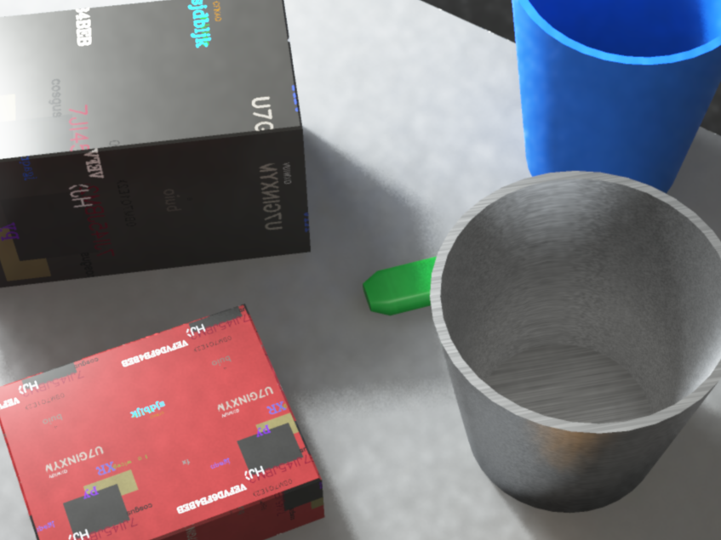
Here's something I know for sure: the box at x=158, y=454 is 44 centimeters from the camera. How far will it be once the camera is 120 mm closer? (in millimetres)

It works out to 320 mm.

